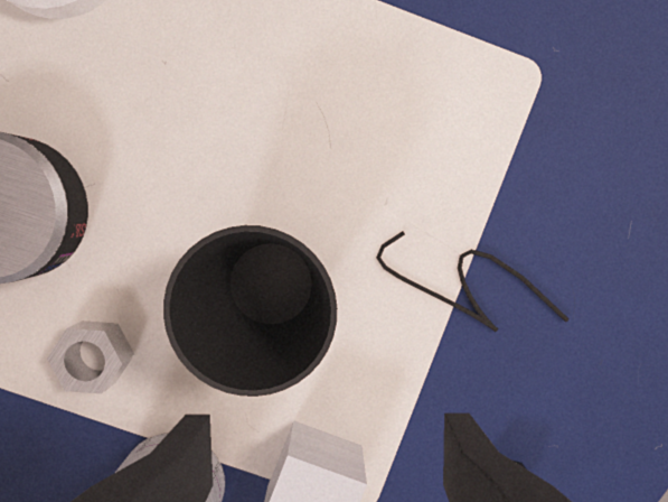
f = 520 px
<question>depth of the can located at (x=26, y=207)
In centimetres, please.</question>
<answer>It's 28.8 cm away.</answer>
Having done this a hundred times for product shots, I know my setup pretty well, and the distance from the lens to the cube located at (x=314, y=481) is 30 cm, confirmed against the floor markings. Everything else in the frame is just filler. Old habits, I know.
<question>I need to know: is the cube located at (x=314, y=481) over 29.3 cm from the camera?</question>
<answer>Yep</answer>
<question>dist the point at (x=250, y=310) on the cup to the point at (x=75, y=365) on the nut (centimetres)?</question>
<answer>I get 11.5 cm.</answer>
